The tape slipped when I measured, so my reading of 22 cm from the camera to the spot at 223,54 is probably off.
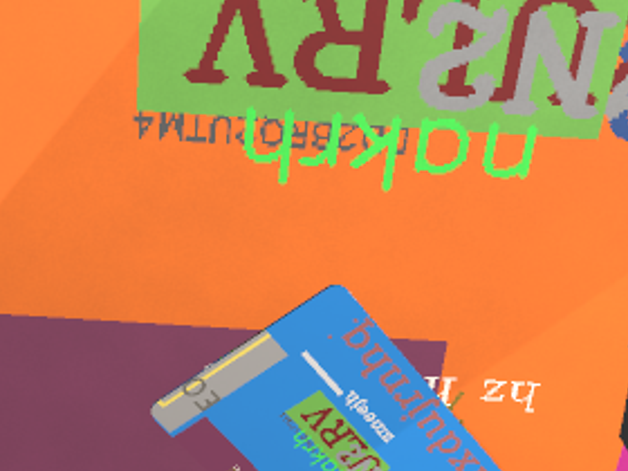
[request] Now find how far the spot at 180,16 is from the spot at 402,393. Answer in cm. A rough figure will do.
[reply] 10 cm
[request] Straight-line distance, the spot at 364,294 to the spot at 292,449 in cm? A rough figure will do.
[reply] 4 cm
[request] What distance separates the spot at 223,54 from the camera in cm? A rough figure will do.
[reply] 19 cm
